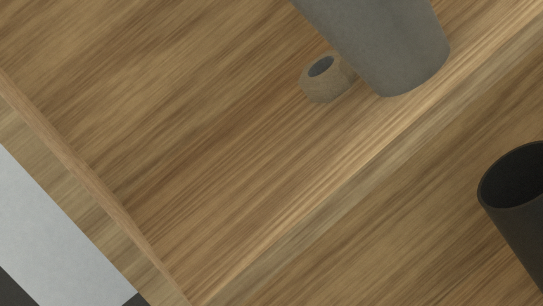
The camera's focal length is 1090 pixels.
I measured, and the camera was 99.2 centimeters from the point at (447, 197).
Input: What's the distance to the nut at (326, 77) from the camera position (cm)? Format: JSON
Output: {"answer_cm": 78.3}
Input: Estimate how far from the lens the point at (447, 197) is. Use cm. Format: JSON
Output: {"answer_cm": 99.2}
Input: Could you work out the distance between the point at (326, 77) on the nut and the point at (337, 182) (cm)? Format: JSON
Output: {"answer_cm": 11.2}
